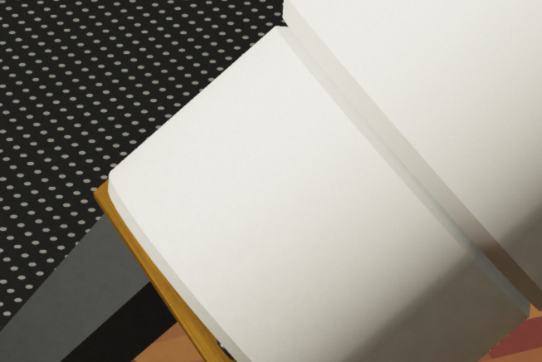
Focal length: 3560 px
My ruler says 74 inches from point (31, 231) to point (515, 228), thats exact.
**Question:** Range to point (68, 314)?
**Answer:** about 24.5 inches

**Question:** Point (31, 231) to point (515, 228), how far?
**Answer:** 74 inches

